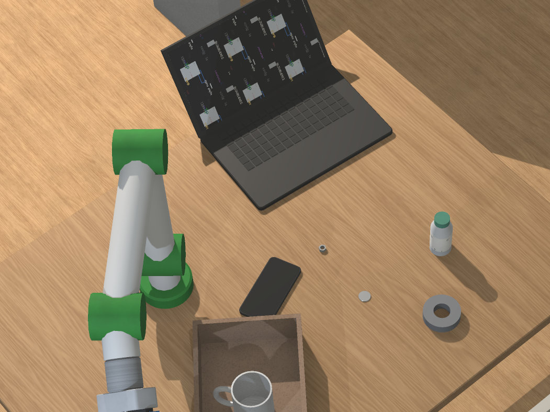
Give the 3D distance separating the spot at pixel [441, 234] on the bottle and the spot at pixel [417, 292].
approx. 0.12 m
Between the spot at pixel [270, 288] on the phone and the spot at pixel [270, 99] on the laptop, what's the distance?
approx. 0.46 m
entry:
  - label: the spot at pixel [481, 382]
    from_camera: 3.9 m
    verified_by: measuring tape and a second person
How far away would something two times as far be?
7.8 m
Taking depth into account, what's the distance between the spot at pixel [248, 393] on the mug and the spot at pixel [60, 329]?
approx. 0.4 m
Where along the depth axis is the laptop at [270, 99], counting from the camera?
approx. 3.43 m
